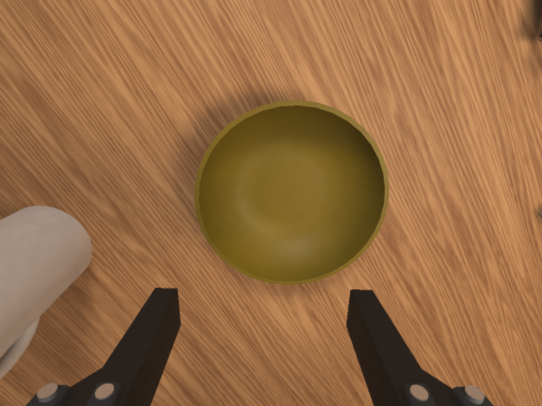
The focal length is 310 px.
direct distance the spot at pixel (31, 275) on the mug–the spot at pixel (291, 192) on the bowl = 17.1 cm
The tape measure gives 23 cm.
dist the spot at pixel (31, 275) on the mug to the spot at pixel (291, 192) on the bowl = 23 cm
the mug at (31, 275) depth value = 24.6 cm
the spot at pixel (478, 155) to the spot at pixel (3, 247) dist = 42.6 cm
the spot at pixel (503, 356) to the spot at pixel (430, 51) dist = 38.6 cm
